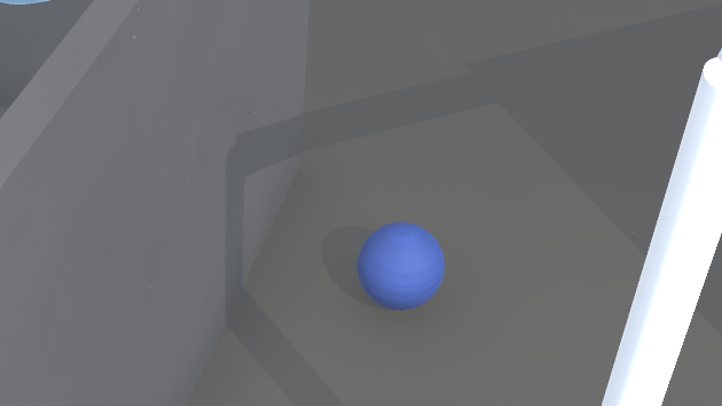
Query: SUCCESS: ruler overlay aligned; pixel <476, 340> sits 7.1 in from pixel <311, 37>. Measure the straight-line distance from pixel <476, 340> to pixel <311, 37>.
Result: 7.1 in
